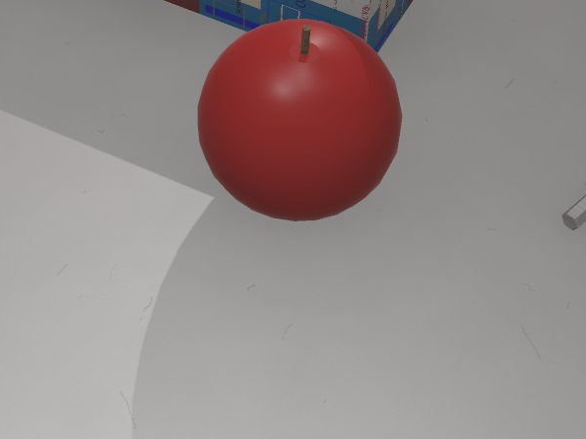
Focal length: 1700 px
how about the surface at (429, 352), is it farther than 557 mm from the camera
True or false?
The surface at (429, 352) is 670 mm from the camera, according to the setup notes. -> true
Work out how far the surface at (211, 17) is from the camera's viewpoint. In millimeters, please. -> 785 mm
